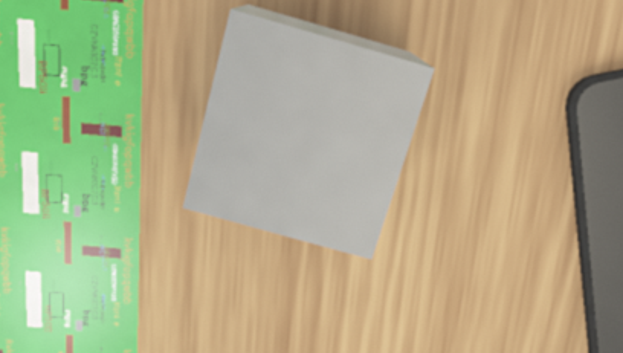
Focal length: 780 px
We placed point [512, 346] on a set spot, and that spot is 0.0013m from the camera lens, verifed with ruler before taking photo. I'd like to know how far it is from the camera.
That 0.0013m doesn't fit this picture. I'd estimate 0.297m.
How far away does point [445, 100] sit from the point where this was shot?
about 0.276m
